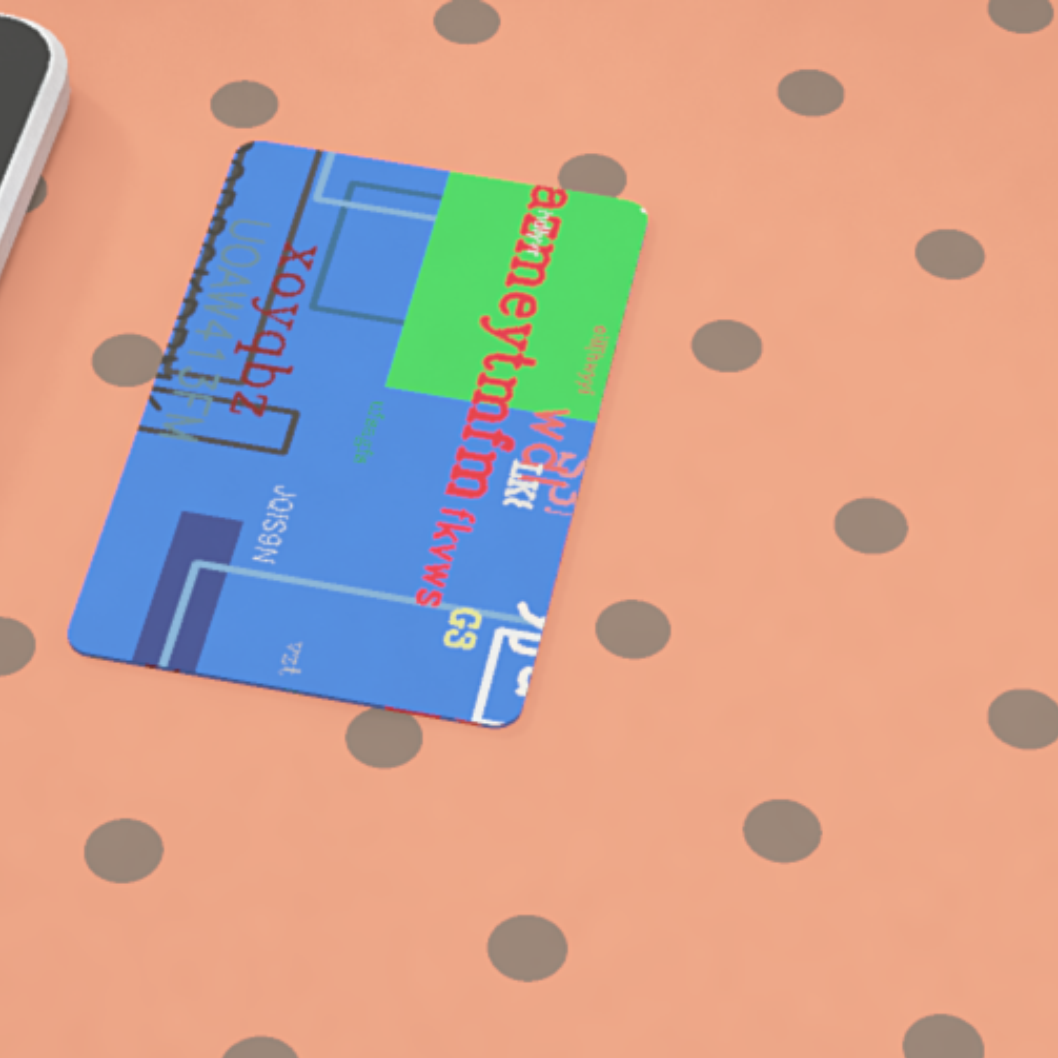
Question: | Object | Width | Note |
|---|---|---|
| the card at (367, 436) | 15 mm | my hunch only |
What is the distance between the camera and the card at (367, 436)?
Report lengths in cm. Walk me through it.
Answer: Real span ≈ 5.4 cm
Edge pixels: (156, 376), (578, 485)
Apparent span = √((578 - 156)² + (485 - 376)²) = 436 px
Focal length ≈ 4050 px
Depth = focal length · real span / apparent span = 4050 · 5.4 / 436 = 50.2 cm
